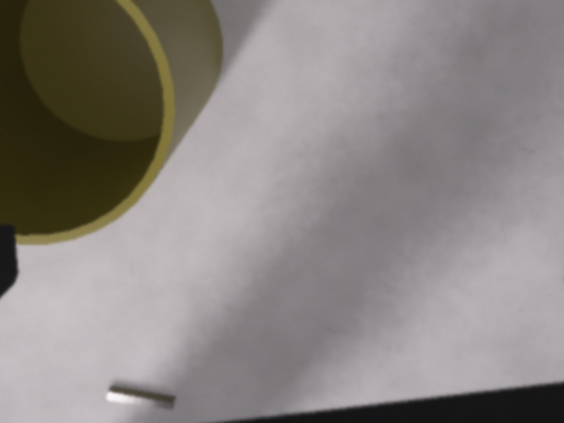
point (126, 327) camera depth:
15 inches.
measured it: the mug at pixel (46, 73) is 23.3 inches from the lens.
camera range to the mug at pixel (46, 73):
23.3 inches.
